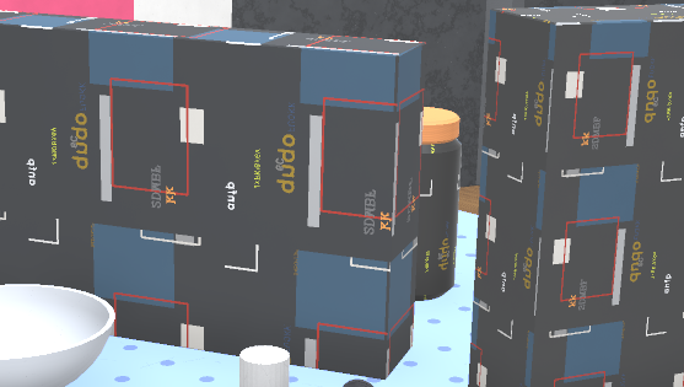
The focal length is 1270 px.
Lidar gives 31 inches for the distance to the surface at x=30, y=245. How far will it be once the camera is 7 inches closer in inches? 24 inches
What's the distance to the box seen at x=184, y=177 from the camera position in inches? 29.2 inches
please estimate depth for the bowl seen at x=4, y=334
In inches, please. 29.3 inches
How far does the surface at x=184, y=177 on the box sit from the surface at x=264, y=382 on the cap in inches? 5.5 inches
